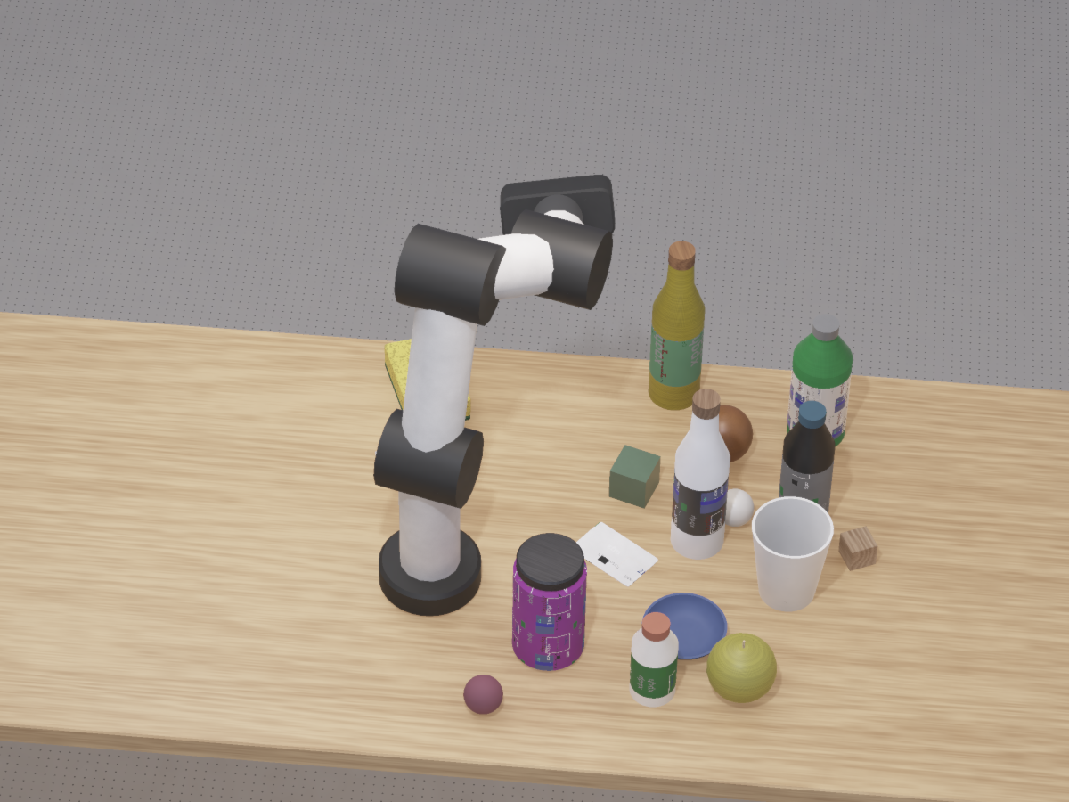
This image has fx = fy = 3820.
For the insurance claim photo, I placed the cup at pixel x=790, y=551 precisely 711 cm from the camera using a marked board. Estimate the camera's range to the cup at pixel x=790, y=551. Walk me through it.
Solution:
Distance from the camera ≈ 711.0 cm (given)
No estimate is needed, so the answer is 711.0 cm.
